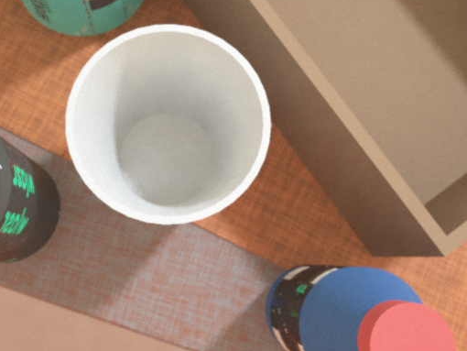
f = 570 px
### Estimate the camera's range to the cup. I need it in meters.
0.348 meters

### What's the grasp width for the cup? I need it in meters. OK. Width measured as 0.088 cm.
I think there's been a mix-up: it looks like 0.088 meters, not 0.088 cm.

